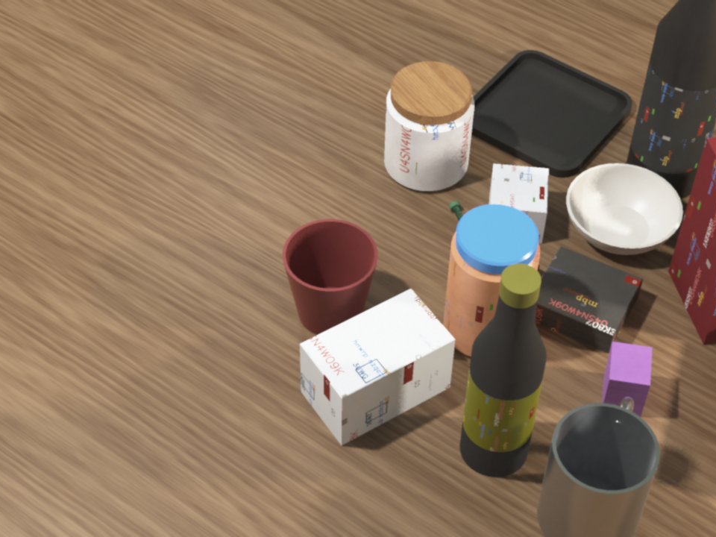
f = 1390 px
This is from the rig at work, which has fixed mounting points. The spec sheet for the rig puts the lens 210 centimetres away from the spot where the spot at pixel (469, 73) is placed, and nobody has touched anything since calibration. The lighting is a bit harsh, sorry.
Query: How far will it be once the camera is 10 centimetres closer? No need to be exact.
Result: 200 centimetres
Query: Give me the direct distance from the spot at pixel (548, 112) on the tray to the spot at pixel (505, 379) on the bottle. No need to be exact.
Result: roughly 66 centimetres
